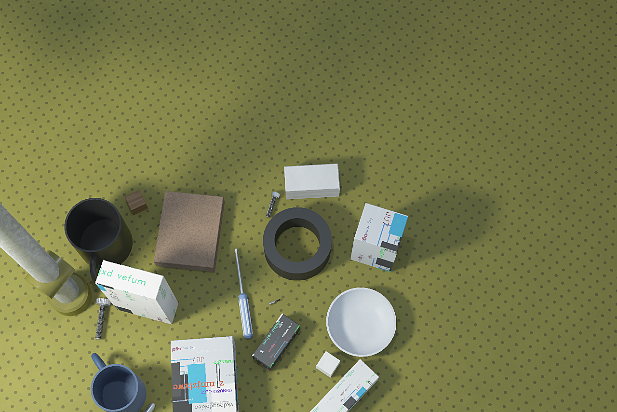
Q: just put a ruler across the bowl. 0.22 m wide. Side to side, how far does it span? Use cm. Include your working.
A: Actual span = 22.0 cm (as stated)
There's nothing to calculate: the width is 22.0 cm.
